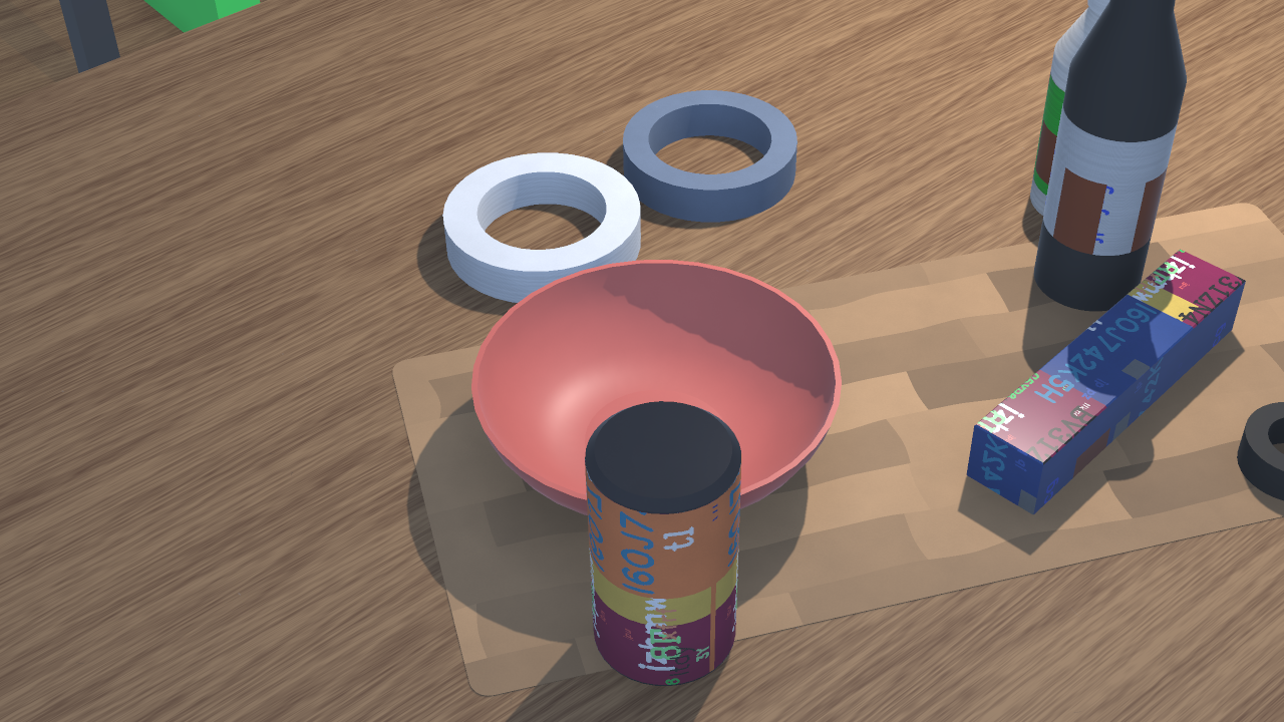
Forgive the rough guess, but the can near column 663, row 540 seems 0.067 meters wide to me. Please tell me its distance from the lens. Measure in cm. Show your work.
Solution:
Actual size ≈ 6.4 cm
Endpoints: (589, 543), (738, 543)
Size in the image = 738 − 589 = 149 px
Focal length ≈ 1740 px
Distance from the camera = focal length × actual size ÷ size in the image = 1740 × 6.4 ÷ 149 = 74.7 cm
